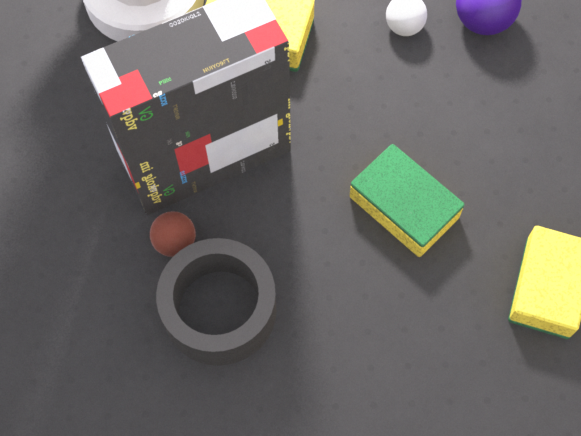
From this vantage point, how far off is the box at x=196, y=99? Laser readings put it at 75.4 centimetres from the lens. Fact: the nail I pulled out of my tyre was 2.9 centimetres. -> 75.4 centimetres
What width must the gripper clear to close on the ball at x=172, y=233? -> 4.1 centimetres
